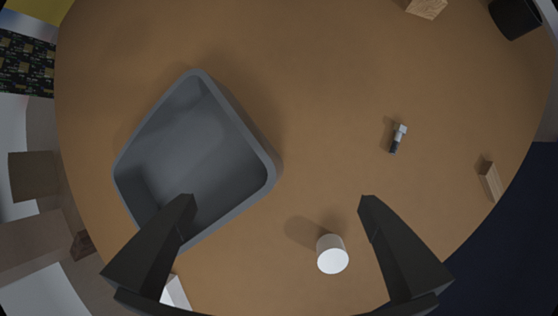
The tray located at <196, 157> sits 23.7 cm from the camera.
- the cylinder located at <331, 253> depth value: 18.5 cm
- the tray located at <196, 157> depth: 23.7 cm
